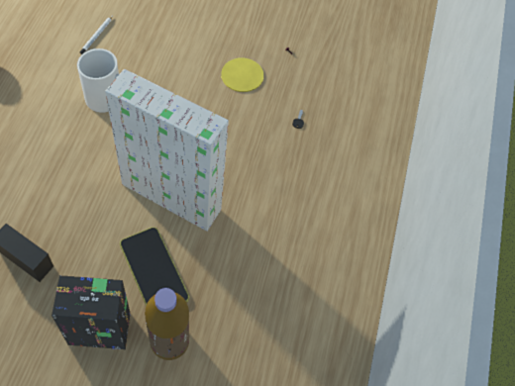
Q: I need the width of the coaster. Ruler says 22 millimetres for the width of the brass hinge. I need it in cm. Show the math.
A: Depth ≈ 141.0 cm
Endpoints: (221, 74), (262, 74)
Apparent span = 262 - 221 = 41 px
Focal length ≈ 660 px
Physical span = depth × apparent span / focal length = 141.0 × 41 / 660 = 8.8 cm
